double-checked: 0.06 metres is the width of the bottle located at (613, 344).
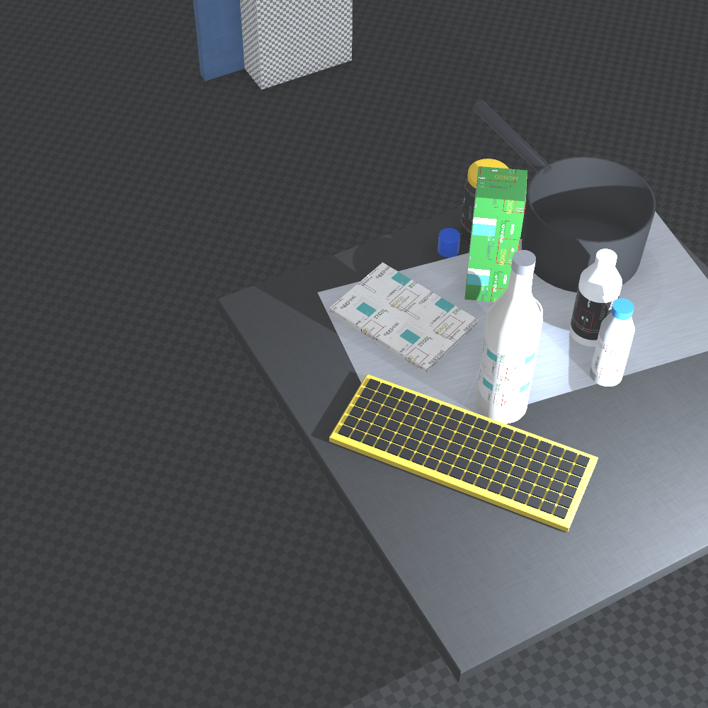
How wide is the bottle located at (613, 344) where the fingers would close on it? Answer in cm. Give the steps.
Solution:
Real size = 6.0 cm (your figure)
Answer: 6.0 cm
